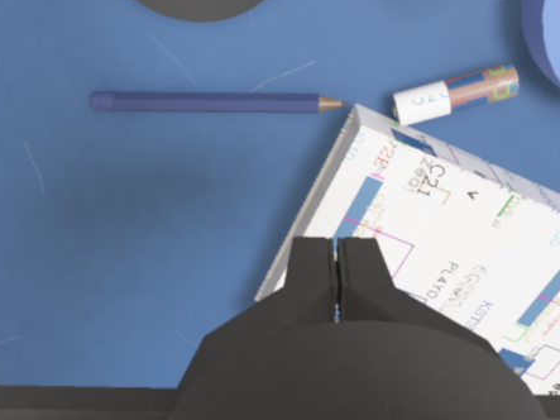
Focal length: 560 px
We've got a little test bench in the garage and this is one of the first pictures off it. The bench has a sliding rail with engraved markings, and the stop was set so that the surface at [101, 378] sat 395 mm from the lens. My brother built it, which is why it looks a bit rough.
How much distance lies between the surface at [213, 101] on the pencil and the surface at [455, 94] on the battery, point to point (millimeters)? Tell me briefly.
Straight line: 120 mm.
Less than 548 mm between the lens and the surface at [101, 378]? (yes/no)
Yes
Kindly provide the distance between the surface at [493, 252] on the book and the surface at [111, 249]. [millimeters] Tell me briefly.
Straight line: 220 mm.
